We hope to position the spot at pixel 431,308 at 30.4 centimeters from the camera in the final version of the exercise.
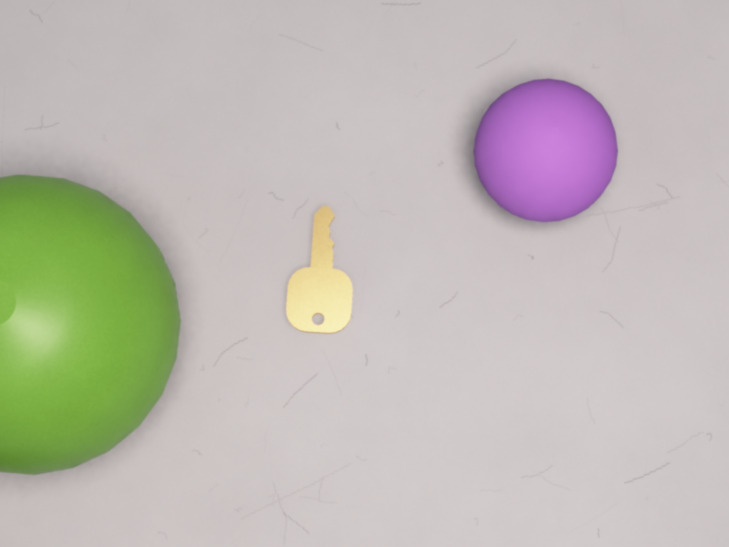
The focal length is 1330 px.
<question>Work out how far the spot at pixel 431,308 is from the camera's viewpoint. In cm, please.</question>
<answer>Looks like 41.3 centimeters.</answer>
